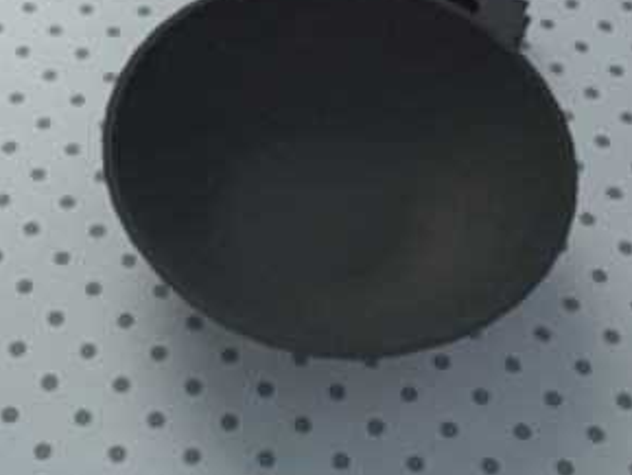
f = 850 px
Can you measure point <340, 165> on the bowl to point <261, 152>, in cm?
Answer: 2.7
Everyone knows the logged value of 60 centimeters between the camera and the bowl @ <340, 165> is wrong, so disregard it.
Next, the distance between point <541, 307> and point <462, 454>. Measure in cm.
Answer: 5.7
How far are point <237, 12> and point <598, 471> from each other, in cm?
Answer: 17.9
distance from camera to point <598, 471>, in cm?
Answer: 25.3
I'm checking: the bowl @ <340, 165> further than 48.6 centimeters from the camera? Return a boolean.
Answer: false
